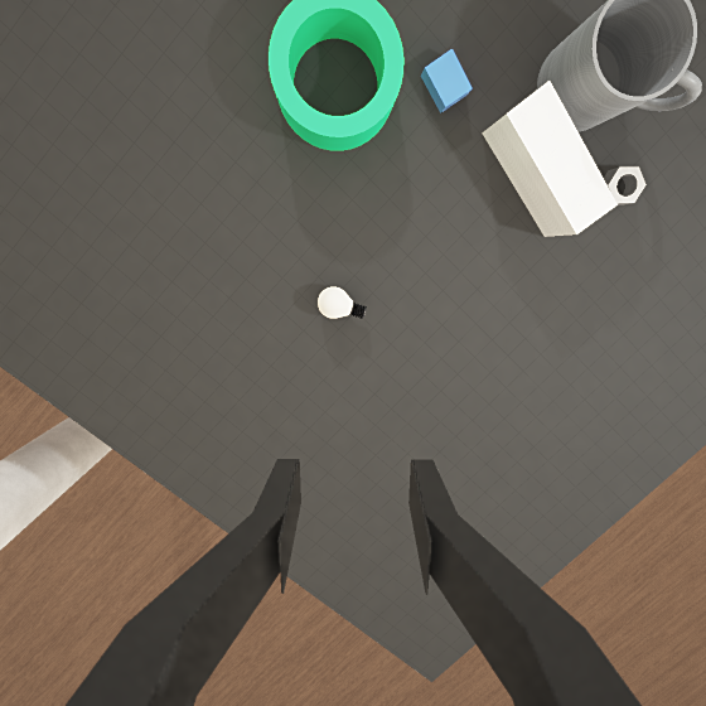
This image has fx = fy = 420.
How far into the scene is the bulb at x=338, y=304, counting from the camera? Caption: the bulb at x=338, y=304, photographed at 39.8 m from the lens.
That 39.8 m doesn't fit this picture. I'd estimate 39.8 cm.
